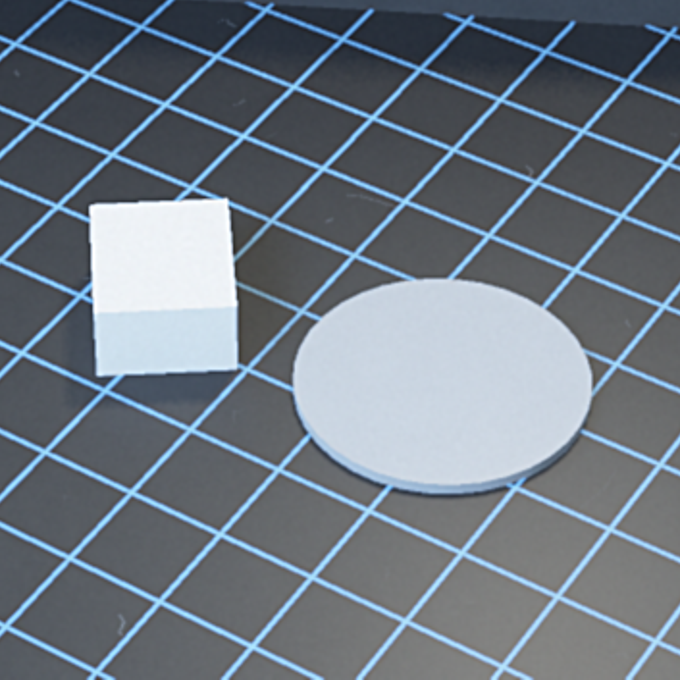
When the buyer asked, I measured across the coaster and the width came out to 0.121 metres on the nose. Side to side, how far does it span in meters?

0.121 metres.

